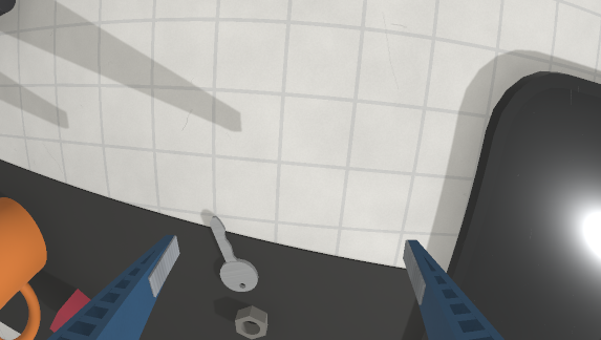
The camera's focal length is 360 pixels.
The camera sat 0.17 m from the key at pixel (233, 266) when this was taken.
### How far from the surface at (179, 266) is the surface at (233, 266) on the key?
0.031 m

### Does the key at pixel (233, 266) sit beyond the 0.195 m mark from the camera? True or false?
false

